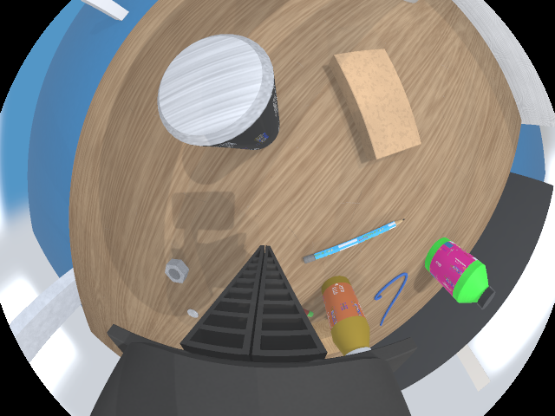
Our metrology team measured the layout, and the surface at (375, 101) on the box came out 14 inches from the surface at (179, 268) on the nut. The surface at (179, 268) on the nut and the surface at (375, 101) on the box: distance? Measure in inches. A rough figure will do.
14
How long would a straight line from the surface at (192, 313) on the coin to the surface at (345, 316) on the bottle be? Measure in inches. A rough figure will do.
12
